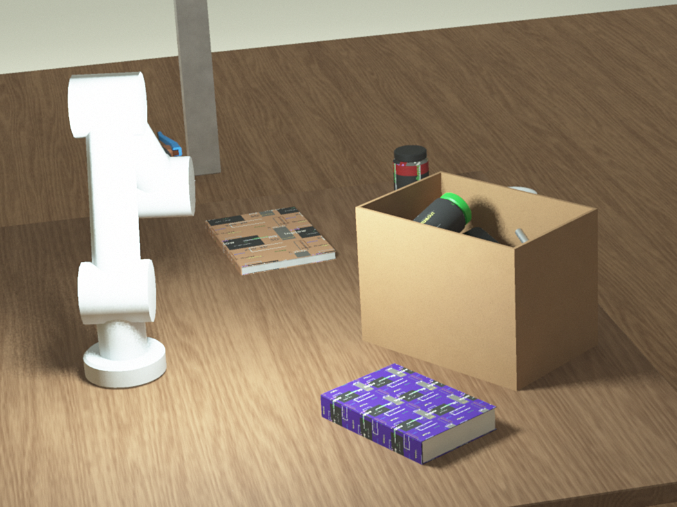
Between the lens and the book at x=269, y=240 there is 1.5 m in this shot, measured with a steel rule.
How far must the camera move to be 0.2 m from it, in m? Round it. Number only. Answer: 1.3
